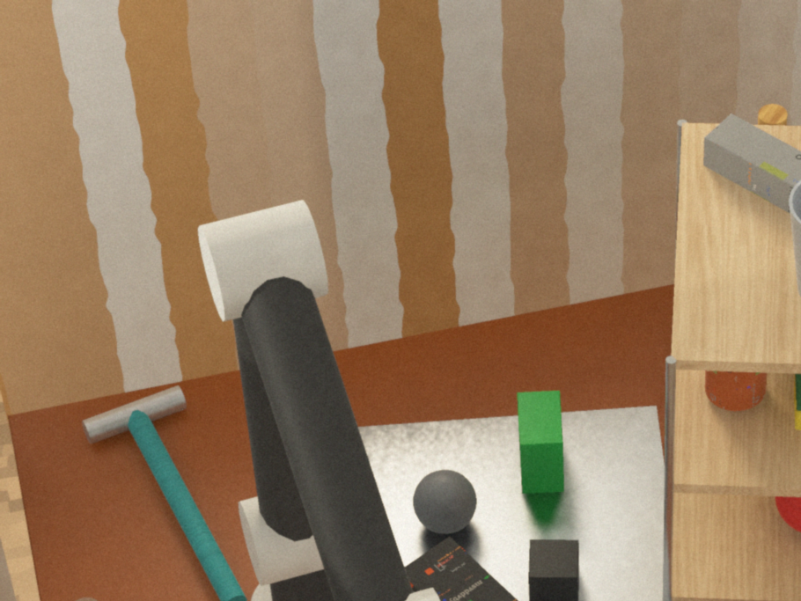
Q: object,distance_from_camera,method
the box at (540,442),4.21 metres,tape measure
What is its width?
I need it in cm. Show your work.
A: Distance = 421.0 cm (from the question)
Edge pixels: (520, 443), (563, 440)
Span in pixels = √((563 - 520)² + (443 - 440)²) = 43 px
Focal length ≈ 3010 px
True span = distance × span in pixels / focal length = 421.0 × 43 / 3010 = 6.0 cm
